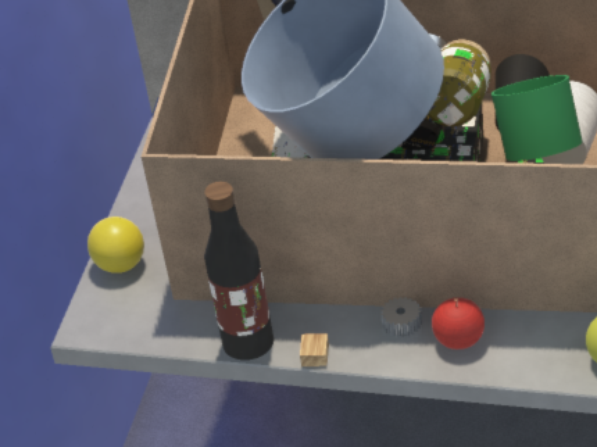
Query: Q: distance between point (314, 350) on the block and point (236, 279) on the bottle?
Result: 0.13 metres
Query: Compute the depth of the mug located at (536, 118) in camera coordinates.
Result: 2.38 metres
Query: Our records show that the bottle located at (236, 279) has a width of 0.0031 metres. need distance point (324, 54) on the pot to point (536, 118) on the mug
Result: 0.28 metres
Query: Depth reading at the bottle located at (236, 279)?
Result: 2.36 metres
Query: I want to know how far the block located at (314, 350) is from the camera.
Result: 2.43 metres
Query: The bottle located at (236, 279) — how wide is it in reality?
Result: That 0.0031 metres doesn't fit this picture. I'd estimate 0.06 metres.
